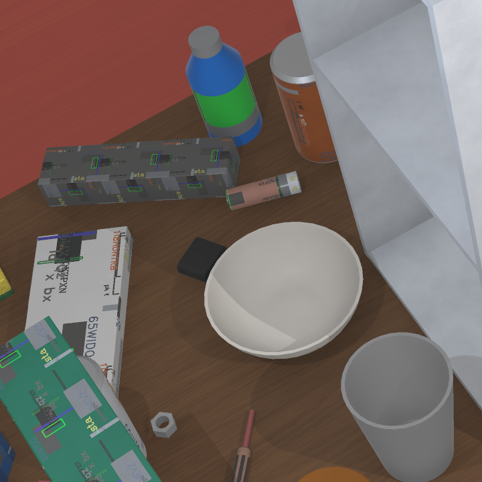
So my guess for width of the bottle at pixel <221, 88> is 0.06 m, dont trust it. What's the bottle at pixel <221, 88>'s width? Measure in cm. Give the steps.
Depth ≈ 149.1 cm
Edges: (194, 95), (248, 76)
Apparent size = √((248 - 194)² + (95 - 76)²) = 57 px
Focal length ≈ 1560 px
Actual size = depth × apparent size / focal length = 149.1 × 57 / 1560 = 5.4 cm
